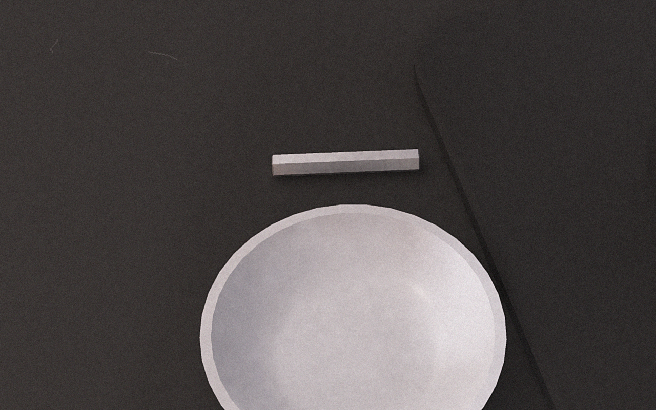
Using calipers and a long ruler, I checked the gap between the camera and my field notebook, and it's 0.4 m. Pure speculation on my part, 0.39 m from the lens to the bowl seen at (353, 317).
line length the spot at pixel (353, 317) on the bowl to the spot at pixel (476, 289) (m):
0.04
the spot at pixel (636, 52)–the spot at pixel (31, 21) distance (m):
0.21
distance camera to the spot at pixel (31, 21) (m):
0.41
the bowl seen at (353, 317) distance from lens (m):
0.33
